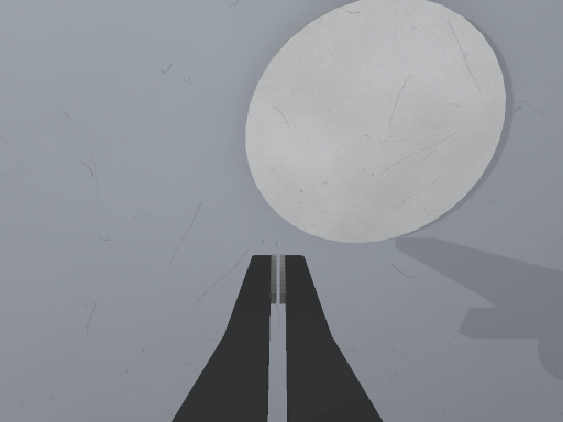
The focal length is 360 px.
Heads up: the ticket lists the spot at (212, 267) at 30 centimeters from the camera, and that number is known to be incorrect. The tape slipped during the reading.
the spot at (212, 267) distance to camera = 17 centimeters
